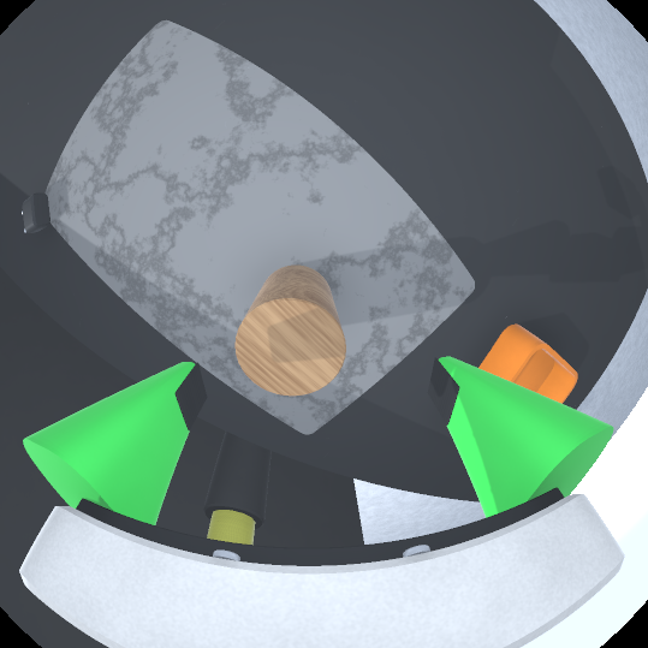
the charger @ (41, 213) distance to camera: 0.13 meters
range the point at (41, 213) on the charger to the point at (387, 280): 0.321 meters
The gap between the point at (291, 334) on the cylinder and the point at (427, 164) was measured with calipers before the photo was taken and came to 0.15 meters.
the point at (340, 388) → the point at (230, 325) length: 0.105 meters
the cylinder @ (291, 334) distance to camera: 0.116 meters
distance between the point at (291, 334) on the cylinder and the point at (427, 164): 0.15 meters
